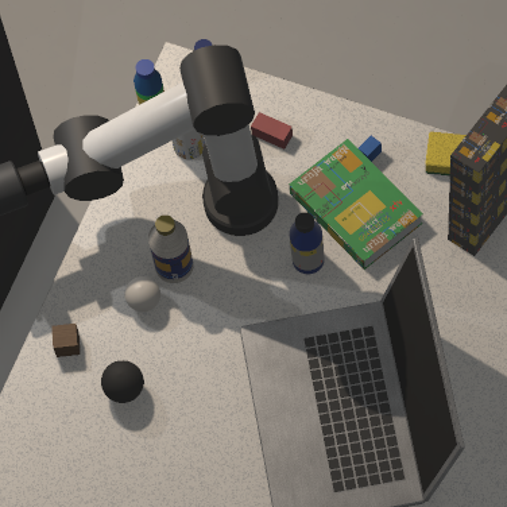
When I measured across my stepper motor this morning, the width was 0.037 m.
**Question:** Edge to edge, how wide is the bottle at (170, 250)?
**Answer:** 0.06 m

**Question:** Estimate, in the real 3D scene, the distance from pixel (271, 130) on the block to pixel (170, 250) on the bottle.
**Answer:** 0.31 m

